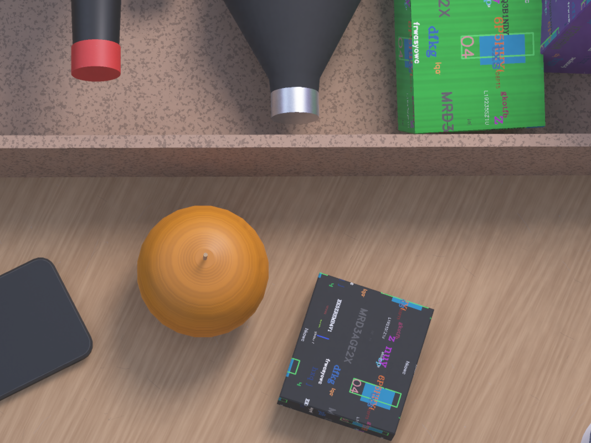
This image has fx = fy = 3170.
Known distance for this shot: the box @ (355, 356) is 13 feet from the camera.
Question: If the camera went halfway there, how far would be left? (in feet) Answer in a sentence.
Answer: That would be 6.5 feet.

